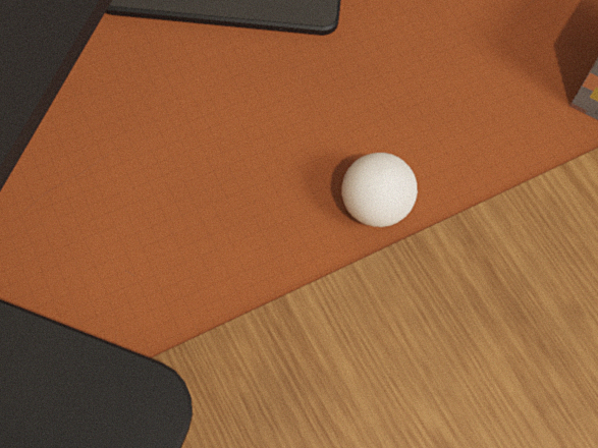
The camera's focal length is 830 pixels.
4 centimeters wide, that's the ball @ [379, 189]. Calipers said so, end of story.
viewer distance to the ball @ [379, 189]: 45 centimeters
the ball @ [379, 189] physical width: 4 centimeters
